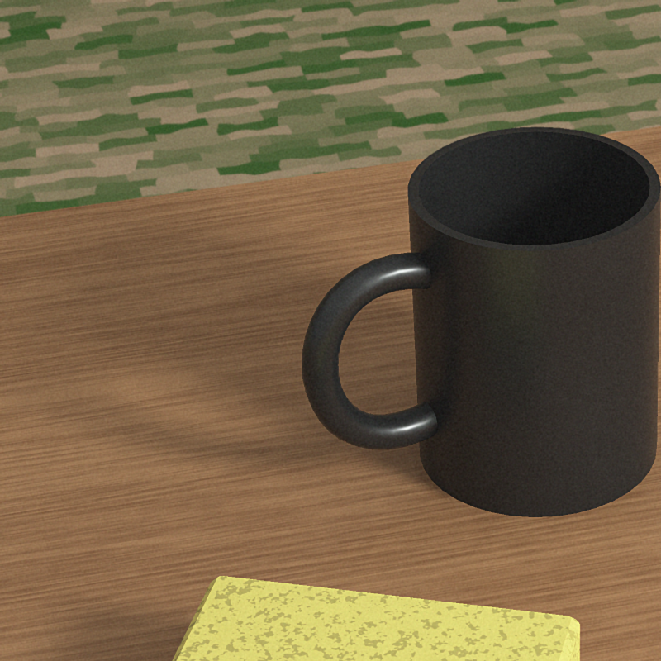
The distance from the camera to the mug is 0.677 metres.
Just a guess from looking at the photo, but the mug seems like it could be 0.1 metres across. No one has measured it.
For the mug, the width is 0.097 metres.
